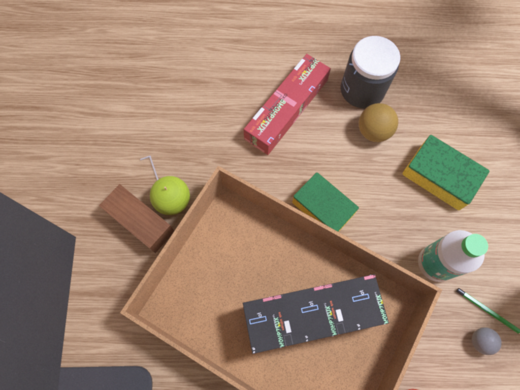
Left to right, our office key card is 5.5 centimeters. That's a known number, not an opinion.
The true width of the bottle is 6 centimeters.
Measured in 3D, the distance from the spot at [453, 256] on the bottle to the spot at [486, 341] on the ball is 14.7 centimeters.
